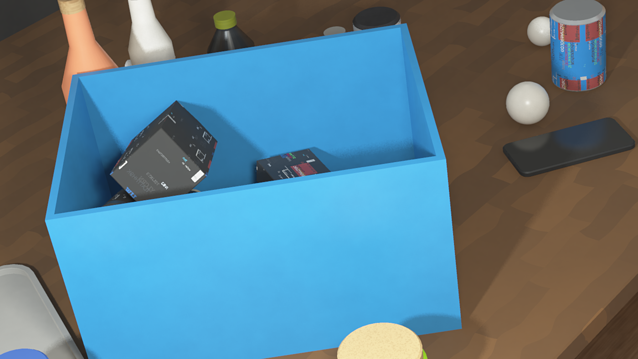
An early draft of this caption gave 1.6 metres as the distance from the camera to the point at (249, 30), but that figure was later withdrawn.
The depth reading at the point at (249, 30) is 2.03 metres.
